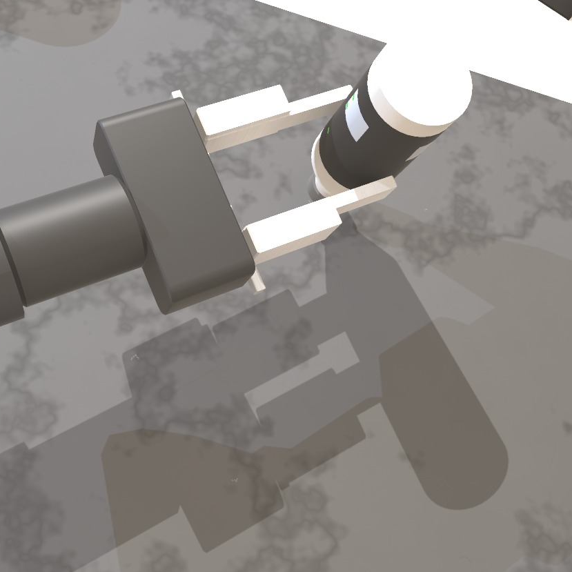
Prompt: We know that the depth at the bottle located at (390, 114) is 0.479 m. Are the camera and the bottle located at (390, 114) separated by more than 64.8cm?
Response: no

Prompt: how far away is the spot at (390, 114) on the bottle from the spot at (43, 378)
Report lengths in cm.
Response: It comes to 28.7cm.

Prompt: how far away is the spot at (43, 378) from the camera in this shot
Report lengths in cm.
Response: The depth is 58.1cm.

